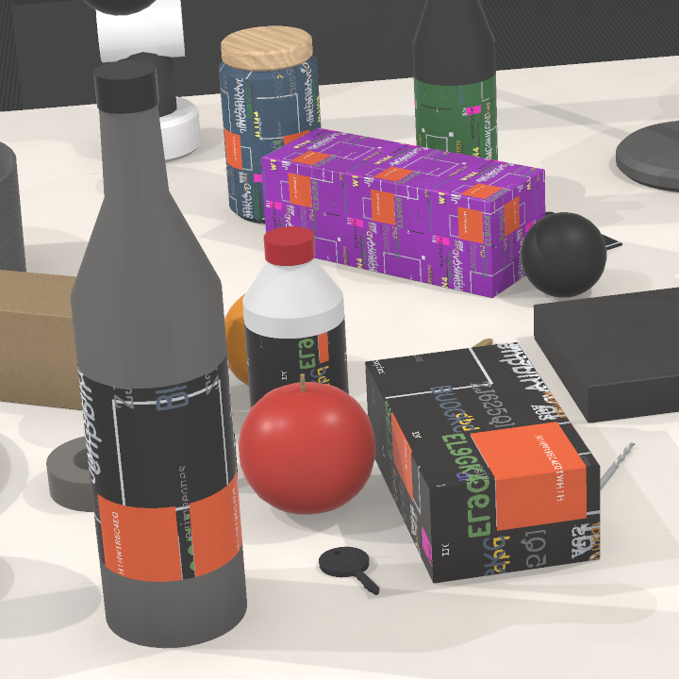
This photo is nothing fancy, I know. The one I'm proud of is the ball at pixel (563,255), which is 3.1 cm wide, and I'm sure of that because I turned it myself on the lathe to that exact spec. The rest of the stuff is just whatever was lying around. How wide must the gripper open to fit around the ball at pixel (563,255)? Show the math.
Real size ≈ 3.1 cm, as given
No estimate is needed, so the answer is 3.1 cm.
